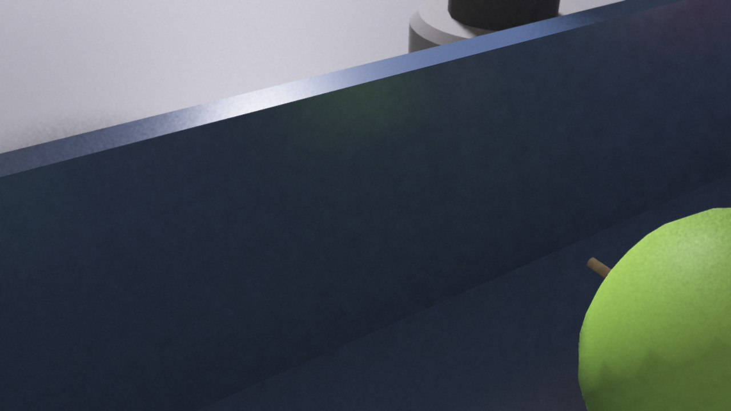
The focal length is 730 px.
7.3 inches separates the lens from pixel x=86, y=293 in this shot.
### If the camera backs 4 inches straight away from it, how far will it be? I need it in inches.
11.3

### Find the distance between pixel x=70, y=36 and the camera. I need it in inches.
20.1

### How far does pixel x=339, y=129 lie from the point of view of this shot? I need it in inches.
8.1

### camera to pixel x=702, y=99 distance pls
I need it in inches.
11.8

